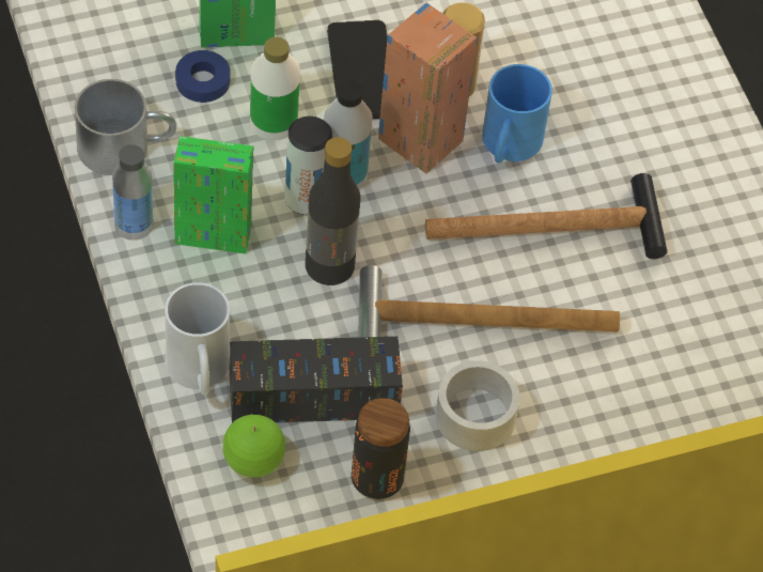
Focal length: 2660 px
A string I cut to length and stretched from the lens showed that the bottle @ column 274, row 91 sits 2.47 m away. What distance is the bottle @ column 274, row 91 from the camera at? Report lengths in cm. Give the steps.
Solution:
Distance = 247.0 cm, as given
So the depth is 247.0 cm.
